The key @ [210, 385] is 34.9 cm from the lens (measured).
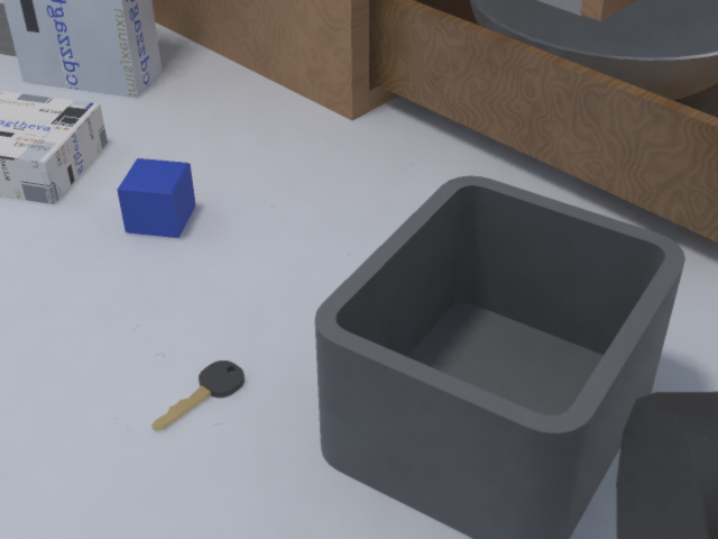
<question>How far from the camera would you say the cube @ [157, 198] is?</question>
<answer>40.9 cm</answer>
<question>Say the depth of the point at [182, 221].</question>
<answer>42.2 cm</answer>
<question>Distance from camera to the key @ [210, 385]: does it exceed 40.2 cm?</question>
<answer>no</answer>
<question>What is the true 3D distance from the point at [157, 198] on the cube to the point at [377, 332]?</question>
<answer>13.1 cm</answer>
